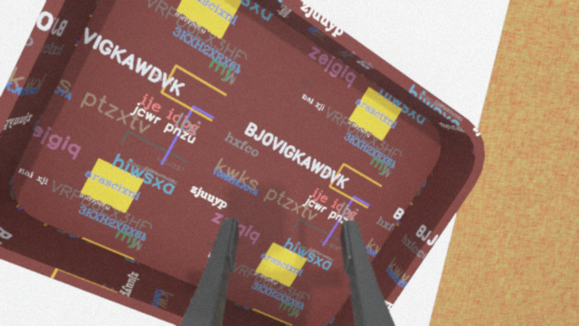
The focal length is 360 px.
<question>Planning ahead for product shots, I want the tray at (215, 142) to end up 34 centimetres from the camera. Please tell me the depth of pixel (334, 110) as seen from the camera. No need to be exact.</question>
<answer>25 centimetres.</answer>
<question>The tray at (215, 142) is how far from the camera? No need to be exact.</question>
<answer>24 centimetres.</answer>
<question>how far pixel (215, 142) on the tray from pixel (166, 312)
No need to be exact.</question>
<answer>11 centimetres.</answer>
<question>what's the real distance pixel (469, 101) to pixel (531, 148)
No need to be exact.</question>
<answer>134 centimetres.</answer>
